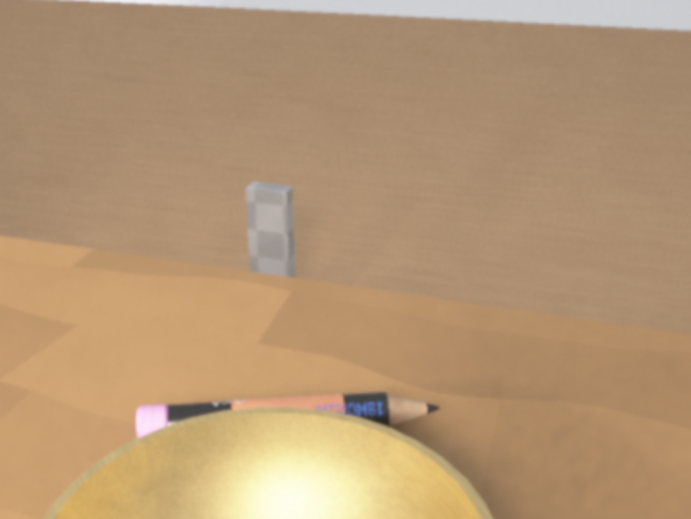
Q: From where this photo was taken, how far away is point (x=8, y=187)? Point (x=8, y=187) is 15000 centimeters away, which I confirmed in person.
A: That 15000 centimeters doesn't fit this picture. I'd estimate 269.1 centimeters.
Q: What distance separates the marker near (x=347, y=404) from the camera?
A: 32.3 centimeters.
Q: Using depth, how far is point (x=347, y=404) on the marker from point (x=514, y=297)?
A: 180.3 centimeters.
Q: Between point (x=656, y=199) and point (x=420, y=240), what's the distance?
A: 71.6 centimeters.
